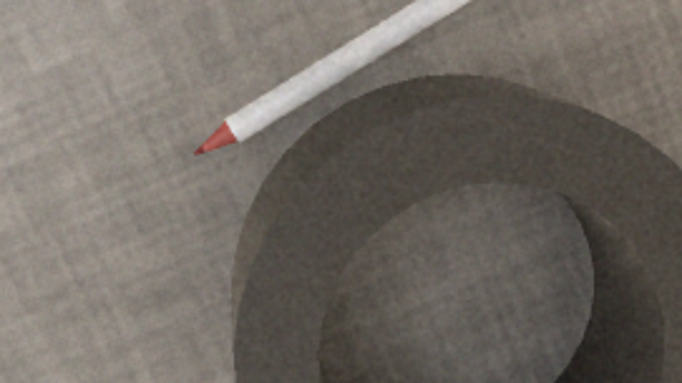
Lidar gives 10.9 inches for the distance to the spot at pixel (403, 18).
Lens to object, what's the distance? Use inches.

The camera sees the spot at pixel (403, 18) at a depth of 10.9 inches.

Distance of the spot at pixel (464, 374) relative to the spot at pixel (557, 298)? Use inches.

Taking depth into account, the spot at pixel (557, 298) and the spot at pixel (464, 374) are 1.2 inches apart.

